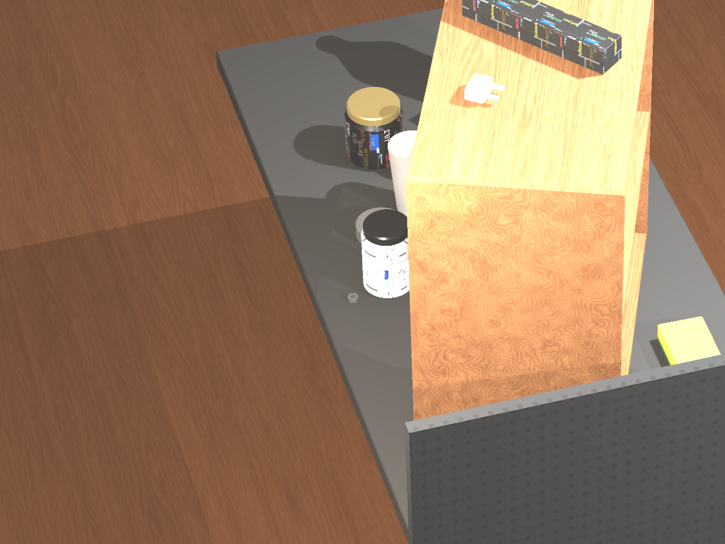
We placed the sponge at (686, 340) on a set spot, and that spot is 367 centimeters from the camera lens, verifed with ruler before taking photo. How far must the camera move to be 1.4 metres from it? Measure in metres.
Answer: That comes to 2.27 metres.
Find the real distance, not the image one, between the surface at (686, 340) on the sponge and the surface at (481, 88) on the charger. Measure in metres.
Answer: I get 0.42 metres.
